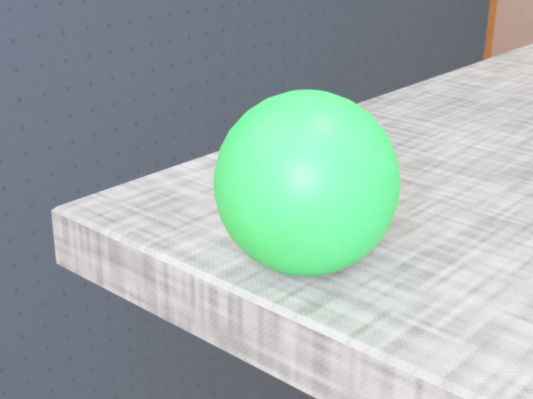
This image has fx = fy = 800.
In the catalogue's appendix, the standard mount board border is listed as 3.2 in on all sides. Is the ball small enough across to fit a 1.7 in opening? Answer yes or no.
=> No
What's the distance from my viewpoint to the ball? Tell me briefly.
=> The ball sits 10 in from the camera.
